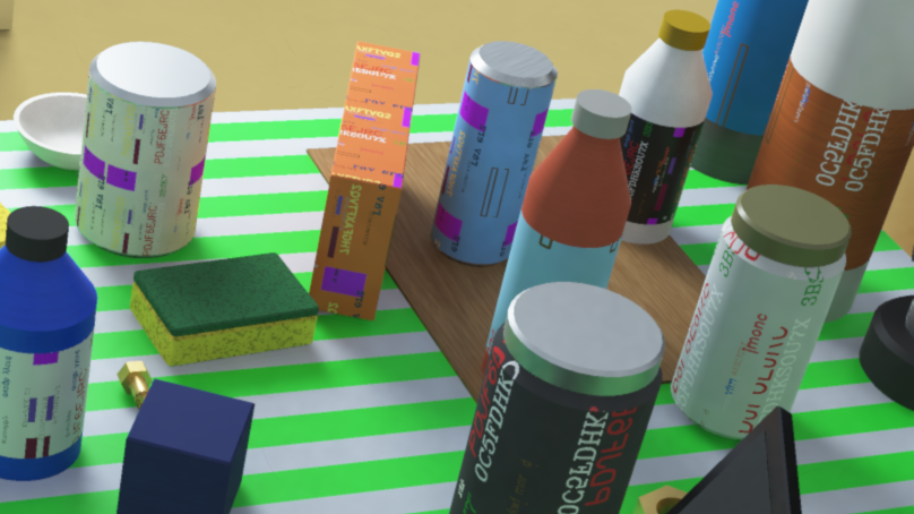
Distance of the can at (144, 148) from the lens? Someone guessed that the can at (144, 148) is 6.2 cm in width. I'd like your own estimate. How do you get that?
Physical size: about 7.3 cm
Endpoints: (82, 141), (205, 159)
Size in the image = sqrt((205 - 82)^2 + (159 - 141)^2) = 124 px
Focal length: about 1990 px
Depth = focal length * physical size / size in the image = 1990 * 7.3 / 124 = 117.2 cm
